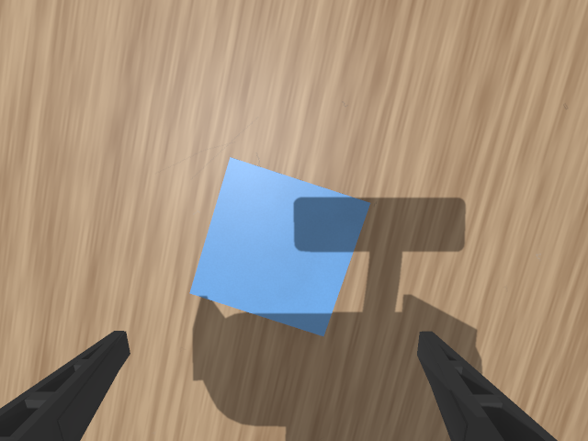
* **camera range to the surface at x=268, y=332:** 17.6 cm
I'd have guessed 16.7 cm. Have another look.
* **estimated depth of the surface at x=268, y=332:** 17.6 cm
